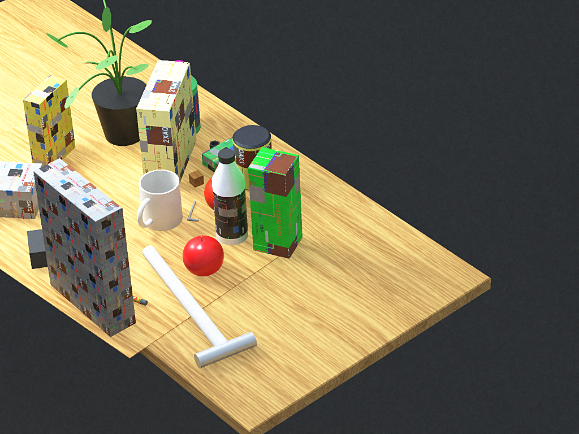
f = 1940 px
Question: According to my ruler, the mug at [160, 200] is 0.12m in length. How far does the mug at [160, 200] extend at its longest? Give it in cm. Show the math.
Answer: True size ≈ 12.0 cm (from the question)
There's nothing to calculate: the length is 12.0 cm.
